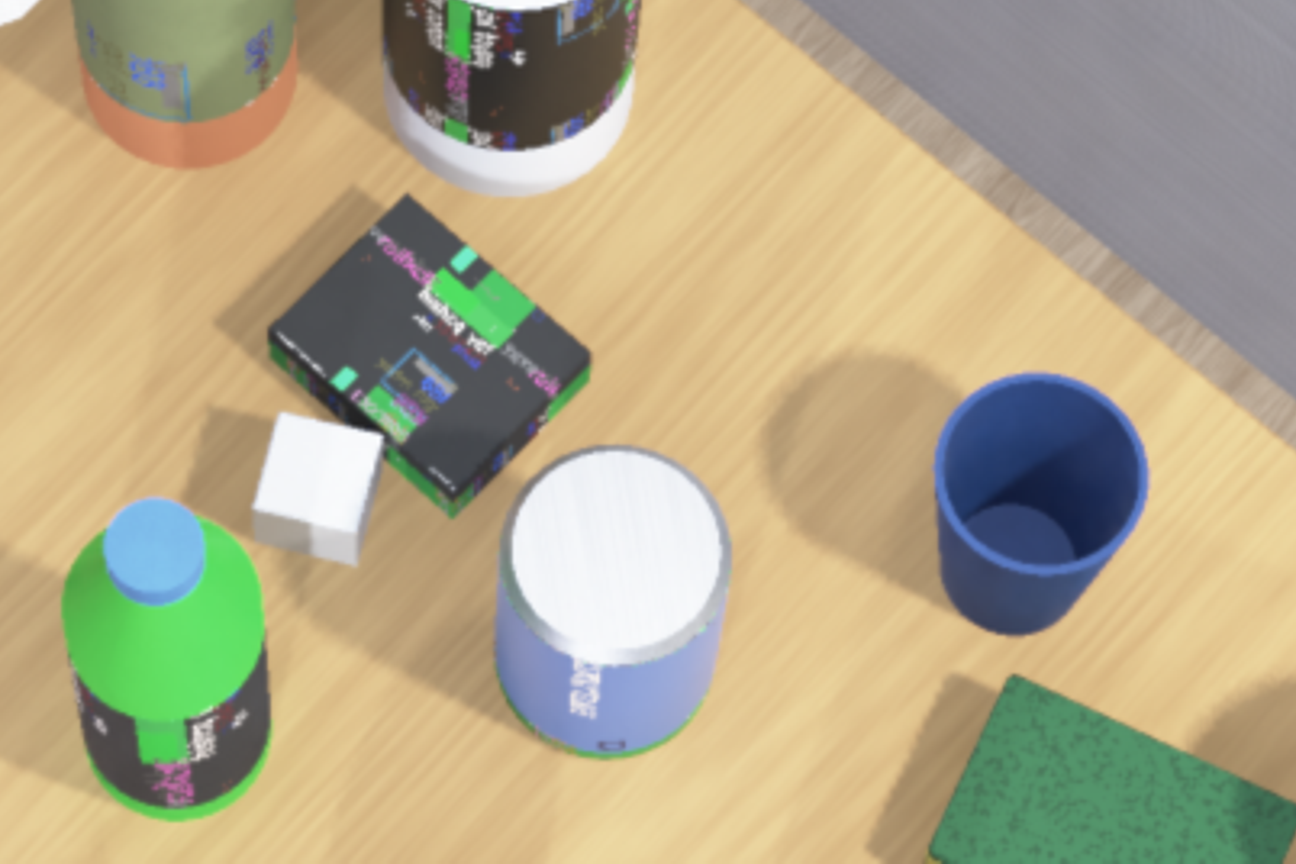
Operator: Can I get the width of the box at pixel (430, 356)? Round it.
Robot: around 0.1 meters
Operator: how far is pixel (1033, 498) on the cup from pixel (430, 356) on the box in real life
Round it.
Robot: around 0.2 meters
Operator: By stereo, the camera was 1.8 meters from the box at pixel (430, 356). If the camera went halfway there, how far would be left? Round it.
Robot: 0.9 meters
